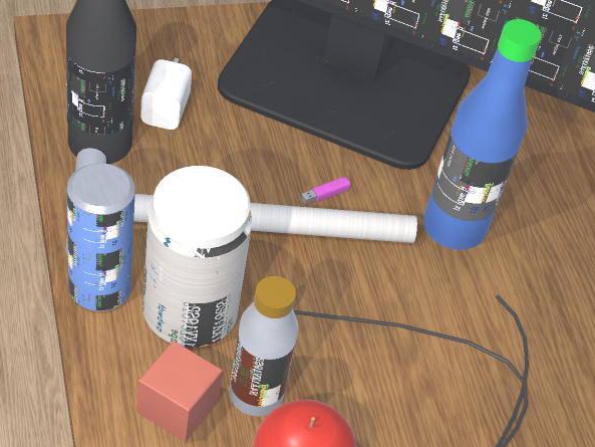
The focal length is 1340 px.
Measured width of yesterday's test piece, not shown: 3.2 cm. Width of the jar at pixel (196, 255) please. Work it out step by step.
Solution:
Distance ≈ 105.3 cm
Edge pixels: (145, 253), (245, 259)
Apparent size = √((245 − 145)² + (259 − 253)²) = 100 px
Real size = distance × apparent size / focal length = 105.3 × 100 / 1340 = 7.9 cm
